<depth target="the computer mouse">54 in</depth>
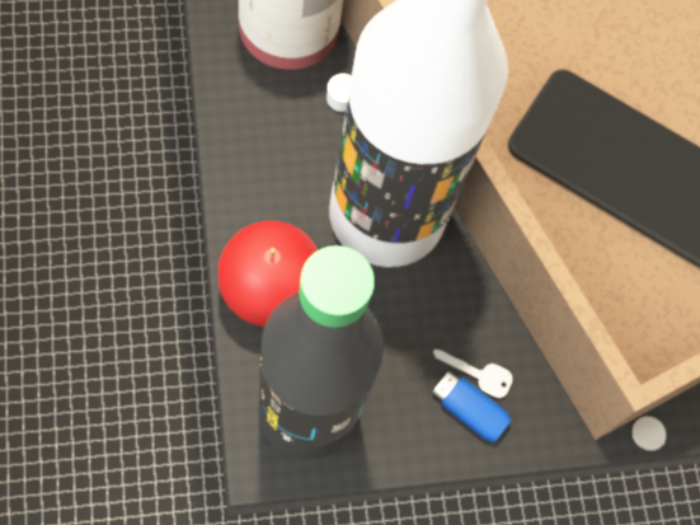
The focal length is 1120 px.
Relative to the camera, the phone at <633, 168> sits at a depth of 29 in.
